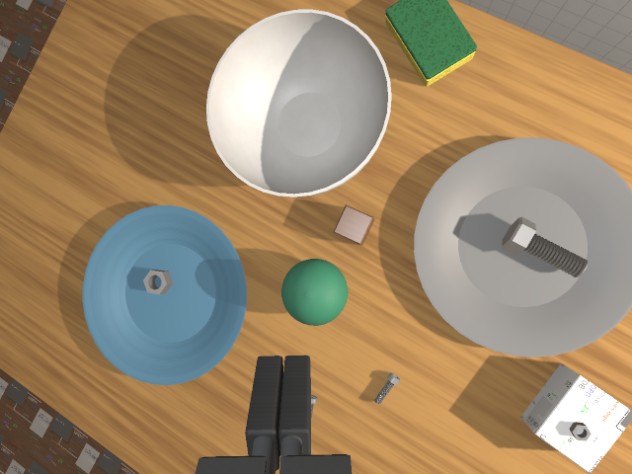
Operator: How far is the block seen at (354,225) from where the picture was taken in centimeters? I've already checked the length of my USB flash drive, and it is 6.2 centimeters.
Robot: Estimated at 40.7 cm.
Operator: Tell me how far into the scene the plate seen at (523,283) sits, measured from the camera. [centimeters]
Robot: 40.2 cm from the camera.
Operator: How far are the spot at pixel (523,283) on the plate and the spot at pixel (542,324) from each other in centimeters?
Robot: Straight line: 4.1 cm.
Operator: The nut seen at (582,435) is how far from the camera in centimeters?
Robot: It's 35.2 cm away.
